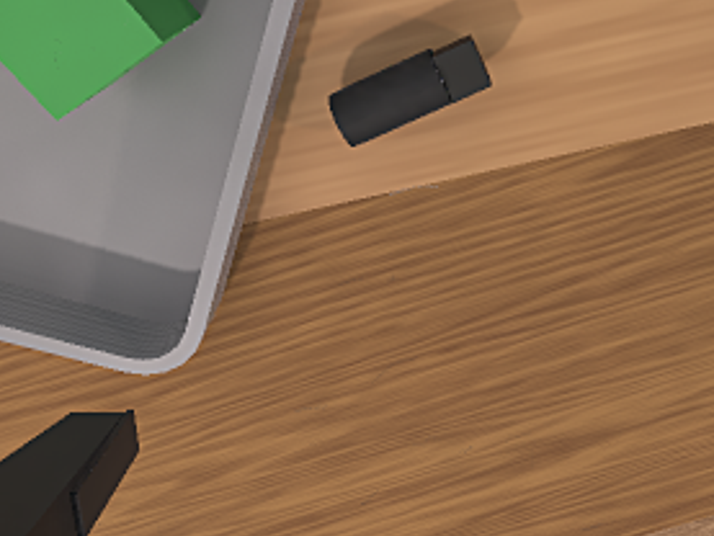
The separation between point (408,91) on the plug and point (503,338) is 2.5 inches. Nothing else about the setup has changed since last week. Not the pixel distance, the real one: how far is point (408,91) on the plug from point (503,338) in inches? 2.5
